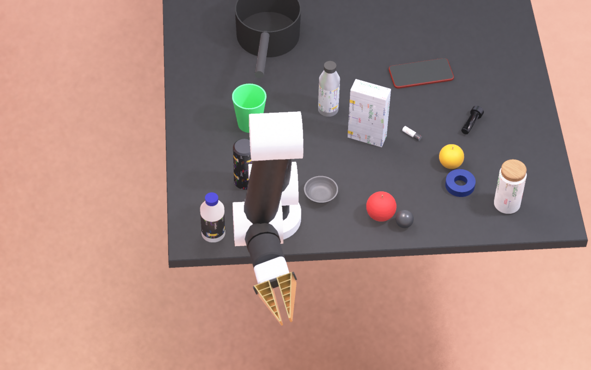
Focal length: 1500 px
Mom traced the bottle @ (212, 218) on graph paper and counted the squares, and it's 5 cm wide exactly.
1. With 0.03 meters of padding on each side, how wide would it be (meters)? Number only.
0.11
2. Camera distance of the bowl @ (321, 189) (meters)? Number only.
3.4
